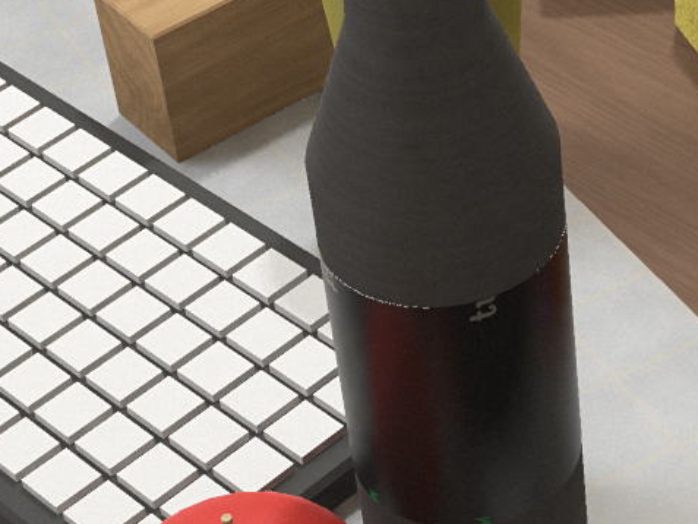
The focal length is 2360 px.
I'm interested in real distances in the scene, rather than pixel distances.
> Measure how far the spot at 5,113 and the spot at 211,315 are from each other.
They're about 13.3 cm apart.
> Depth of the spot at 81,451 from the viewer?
About 66.5 cm.
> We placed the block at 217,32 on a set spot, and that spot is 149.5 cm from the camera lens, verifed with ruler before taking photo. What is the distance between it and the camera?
Based on your figure, 149.5 cm.
